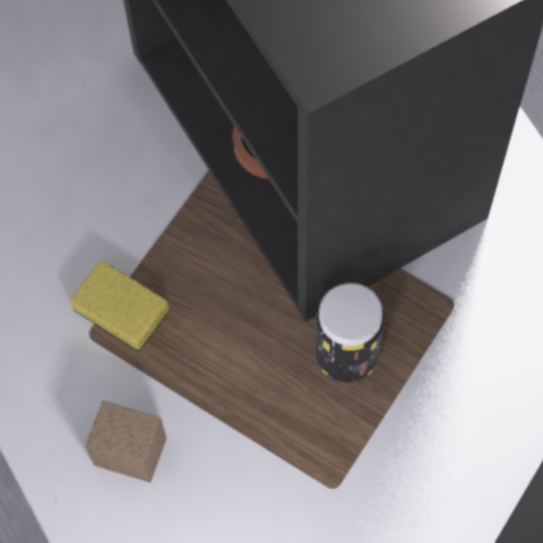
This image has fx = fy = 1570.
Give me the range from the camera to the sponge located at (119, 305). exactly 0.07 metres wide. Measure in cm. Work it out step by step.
Real span ≈ 7.0 cm, as given
Opposite edges: (104, 330), (135, 281)
Span in the image = √((135 - 104)² + (330 - 281)²) = 58 px
Distance = focal length × real span / span in the image = 1570 × 7.0 / 58 = 189.5 cm
